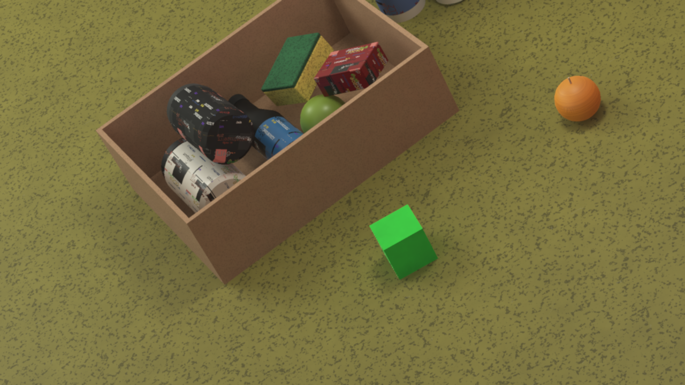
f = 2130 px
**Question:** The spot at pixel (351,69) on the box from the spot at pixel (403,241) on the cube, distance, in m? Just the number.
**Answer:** 0.31

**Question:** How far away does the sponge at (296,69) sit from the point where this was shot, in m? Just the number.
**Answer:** 2.94

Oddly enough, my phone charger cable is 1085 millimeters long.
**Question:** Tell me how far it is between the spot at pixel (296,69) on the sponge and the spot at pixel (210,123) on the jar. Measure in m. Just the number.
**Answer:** 0.18

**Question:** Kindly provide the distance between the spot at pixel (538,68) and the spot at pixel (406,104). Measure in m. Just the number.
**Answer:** 0.19

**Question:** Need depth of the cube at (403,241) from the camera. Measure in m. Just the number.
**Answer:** 2.68

